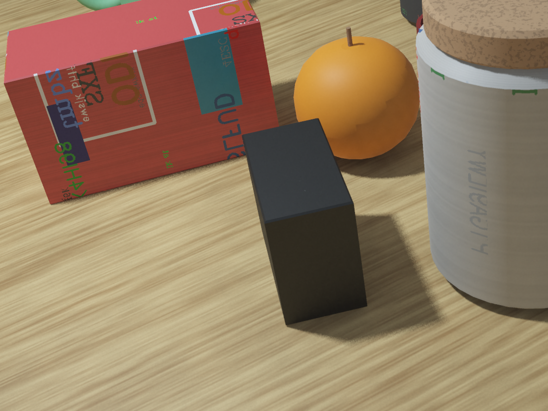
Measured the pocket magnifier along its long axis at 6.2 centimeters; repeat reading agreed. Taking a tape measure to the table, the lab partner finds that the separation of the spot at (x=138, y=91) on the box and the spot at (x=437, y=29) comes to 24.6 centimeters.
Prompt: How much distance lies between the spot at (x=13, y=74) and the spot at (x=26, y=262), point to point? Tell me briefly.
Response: It comes to 11.9 centimeters.

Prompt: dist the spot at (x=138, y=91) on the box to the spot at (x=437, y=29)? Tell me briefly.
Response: No need to estimate: it's 24.6 centimeters.

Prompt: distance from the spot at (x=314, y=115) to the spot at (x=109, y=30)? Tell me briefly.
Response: Straight line: 15.3 centimeters.

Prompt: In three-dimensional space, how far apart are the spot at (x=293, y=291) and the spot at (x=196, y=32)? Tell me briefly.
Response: Straight line: 19.9 centimeters.

